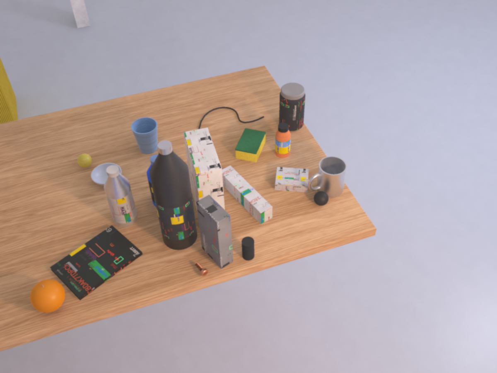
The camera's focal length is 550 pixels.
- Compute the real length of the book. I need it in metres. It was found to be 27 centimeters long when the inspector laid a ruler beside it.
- 0.27 m
